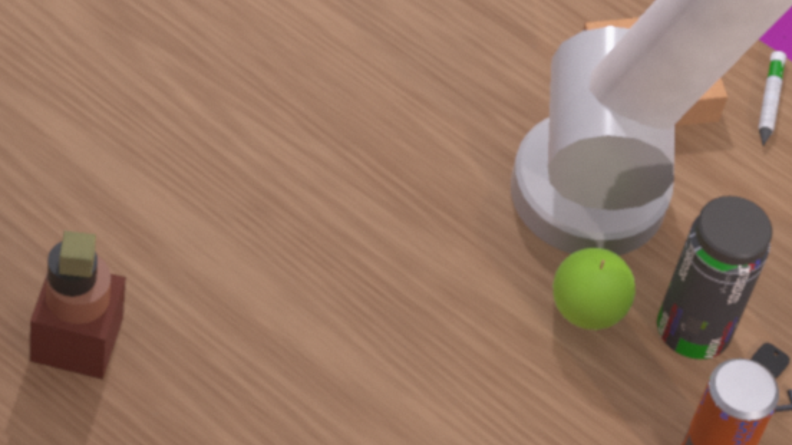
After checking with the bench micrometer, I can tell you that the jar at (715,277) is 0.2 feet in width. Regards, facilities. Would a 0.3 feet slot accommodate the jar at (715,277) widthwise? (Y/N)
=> Y
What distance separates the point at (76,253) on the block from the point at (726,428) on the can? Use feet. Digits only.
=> 1.7
